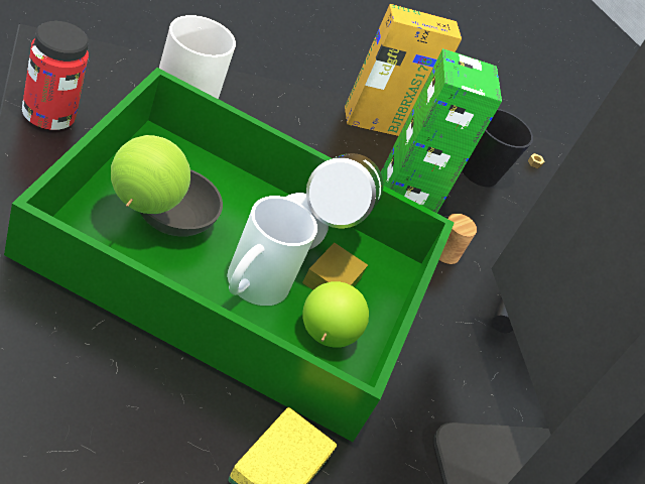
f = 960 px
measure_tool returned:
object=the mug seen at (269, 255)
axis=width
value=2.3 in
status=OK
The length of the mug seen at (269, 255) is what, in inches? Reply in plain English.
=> It's 4 in long.
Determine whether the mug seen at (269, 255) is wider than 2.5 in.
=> No.
